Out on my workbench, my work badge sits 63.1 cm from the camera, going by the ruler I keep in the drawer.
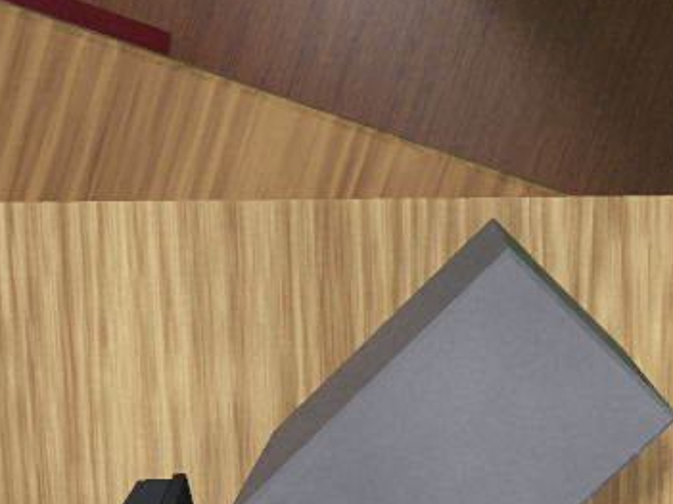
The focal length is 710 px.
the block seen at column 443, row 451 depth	13.3 cm
